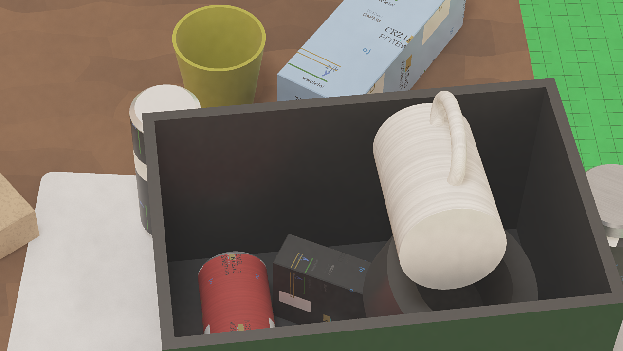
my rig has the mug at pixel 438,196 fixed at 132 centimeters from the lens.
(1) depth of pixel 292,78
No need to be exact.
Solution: That's 166 centimeters.
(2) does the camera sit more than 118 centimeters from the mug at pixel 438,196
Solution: yes
